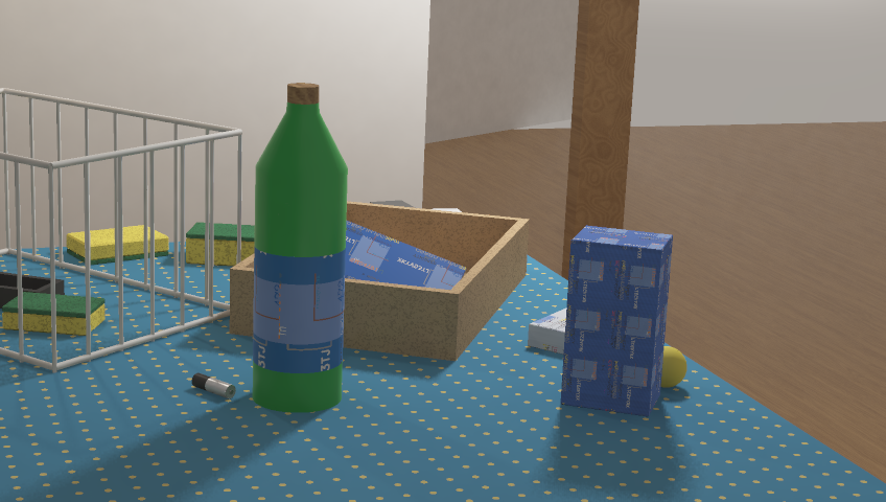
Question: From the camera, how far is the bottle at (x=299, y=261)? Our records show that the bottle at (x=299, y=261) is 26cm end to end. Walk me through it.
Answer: Actual span ~ 26.0 cm, as given
Edge pixels: (298, 412), (302, 83)
Span in the image = sqrt((302 - 298)**2 + (412 - 83)**2) = 329 px
Focal length ~ 1560 px
Distance from the camera = focal length * actual span / span in the image = 1560 * 26.0 / 329 = 123.3 cm
